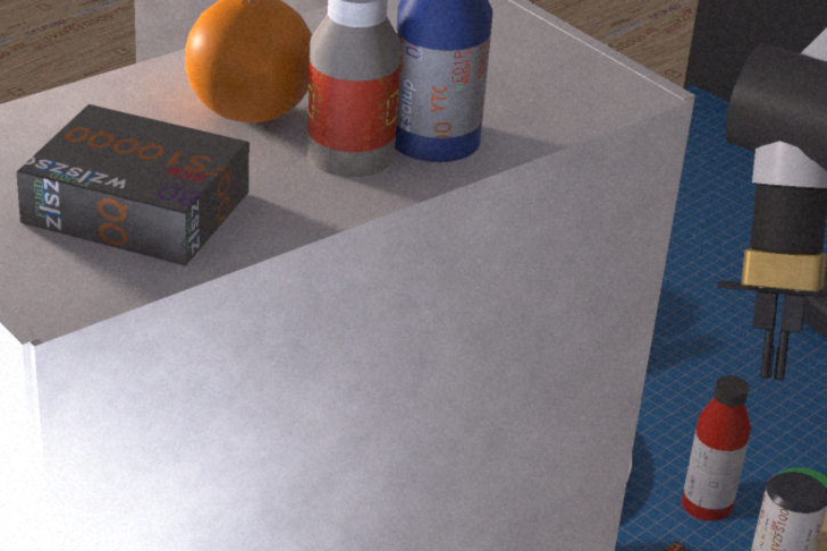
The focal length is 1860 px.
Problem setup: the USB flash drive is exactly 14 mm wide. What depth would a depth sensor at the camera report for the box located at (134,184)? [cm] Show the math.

Real span: about 10.4 cm
Endpoints: (29, 159), (234, 207)
Span in pixels = sqrt((234 - 29)^2 + (207 - 159)^2) = 211 px
Distance from the camera = focal length * real span / span in pixels = 1860 * 10.4 / 211 = 91.7 cm
